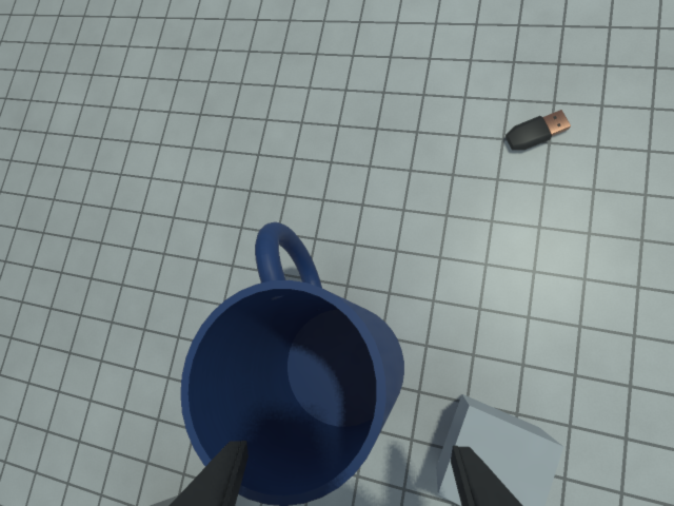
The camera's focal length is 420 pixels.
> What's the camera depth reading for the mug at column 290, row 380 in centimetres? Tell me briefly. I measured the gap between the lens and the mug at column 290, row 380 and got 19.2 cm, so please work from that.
In camera coordinates, the mug at column 290, row 380 has a depth of 19.2 cm.
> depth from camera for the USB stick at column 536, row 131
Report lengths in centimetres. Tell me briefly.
The distance from the camera to the USB stick at column 536, row 131 is 18.8 cm.
